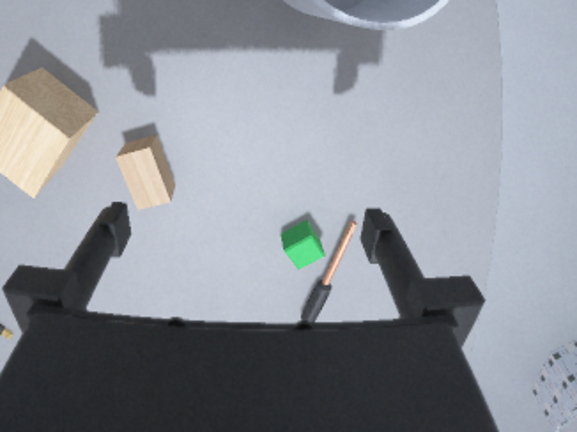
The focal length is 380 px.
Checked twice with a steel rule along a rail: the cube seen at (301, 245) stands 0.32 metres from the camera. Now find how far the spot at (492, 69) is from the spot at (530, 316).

1.968 metres

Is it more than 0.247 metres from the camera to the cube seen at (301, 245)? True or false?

true

